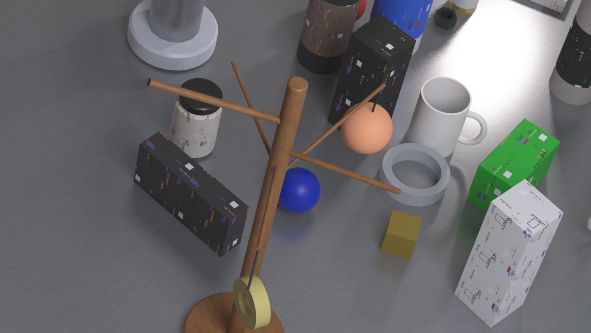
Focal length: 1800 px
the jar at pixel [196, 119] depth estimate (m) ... 2.57
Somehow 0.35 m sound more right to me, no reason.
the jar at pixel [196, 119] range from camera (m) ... 2.57
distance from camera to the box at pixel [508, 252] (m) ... 2.43
